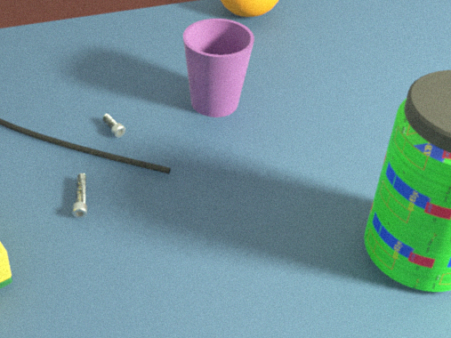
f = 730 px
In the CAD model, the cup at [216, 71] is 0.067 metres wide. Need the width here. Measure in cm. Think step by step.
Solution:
Actual size ~ 6.7 cm (as stated)
There's nothing to calculate: the width is 6.7 cm.
